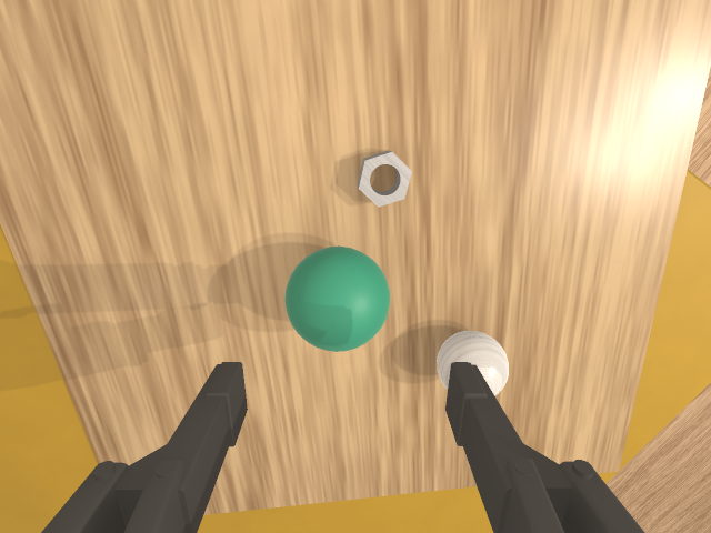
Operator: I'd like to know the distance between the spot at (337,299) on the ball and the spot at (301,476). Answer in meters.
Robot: 0.184
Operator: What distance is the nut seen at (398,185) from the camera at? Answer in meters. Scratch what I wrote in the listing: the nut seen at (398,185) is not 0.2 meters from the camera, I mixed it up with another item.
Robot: 0.206
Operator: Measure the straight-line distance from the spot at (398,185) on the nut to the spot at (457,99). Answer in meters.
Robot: 0.055
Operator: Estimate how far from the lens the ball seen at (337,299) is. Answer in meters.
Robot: 0.181
